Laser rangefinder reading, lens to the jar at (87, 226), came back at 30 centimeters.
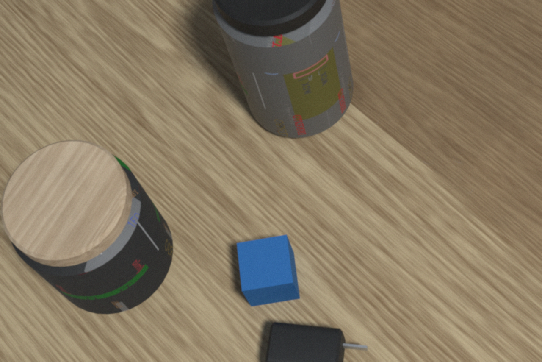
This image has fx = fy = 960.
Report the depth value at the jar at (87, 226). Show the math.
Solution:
Depth = 30.0 cm (your figure)
There's nothing to calculate: the depth is 30.0 cm.
